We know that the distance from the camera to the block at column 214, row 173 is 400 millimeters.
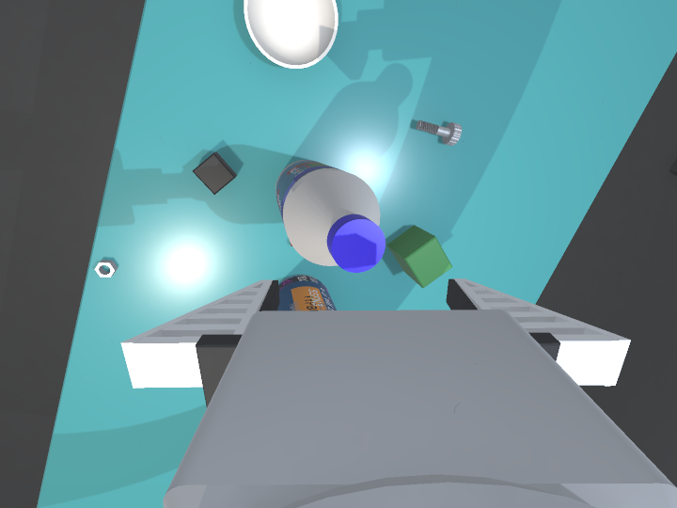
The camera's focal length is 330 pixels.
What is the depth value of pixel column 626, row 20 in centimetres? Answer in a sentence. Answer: The camera is 49 cm from pixel column 626, row 20.
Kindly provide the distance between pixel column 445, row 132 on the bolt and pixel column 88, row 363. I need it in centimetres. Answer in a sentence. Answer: It comes to 59.9 cm.
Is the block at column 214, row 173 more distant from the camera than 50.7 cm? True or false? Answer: False.
